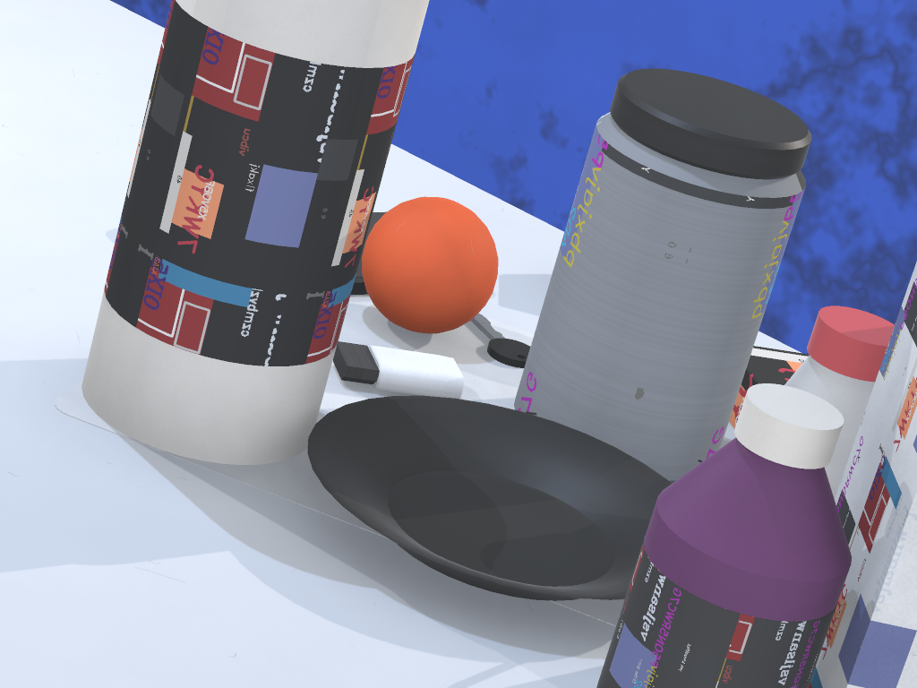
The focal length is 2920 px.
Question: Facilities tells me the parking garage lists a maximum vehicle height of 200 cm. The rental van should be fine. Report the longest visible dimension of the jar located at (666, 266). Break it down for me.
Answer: Distance ≈ 112.7 cm
Edge pixels: (607, 443), (724, 82)
Span in pixels = √((724 - 607)² + (443 - 82)²) = 379 px
Actual span = distance · span in pixels / focal length = 112.7 · 379 / 2920 = 14.6 cm
